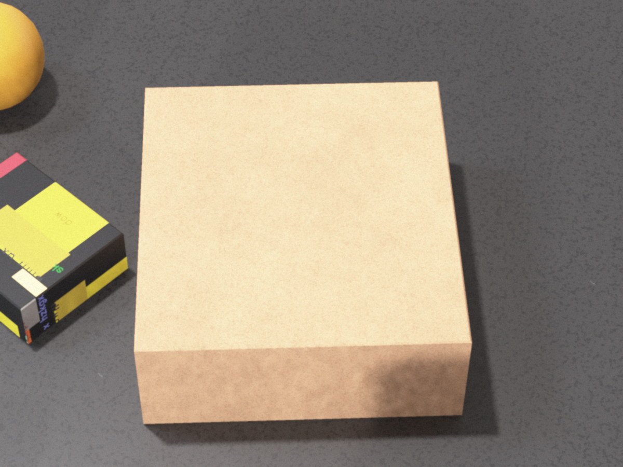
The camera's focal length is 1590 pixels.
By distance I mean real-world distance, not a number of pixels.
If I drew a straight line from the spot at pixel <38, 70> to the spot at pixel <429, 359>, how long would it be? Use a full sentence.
The direct distance between the spot at pixel <38, 70> and the spot at pixel <429, 359> works out to 297 millimetres.
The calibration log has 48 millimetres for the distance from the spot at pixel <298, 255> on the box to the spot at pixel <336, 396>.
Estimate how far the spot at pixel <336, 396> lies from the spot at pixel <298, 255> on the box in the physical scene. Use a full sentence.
Measured in 3D, the distance from the spot at pixel <298, 255> on the box to the spot at pixel <336, 396> is 48 millimetres.
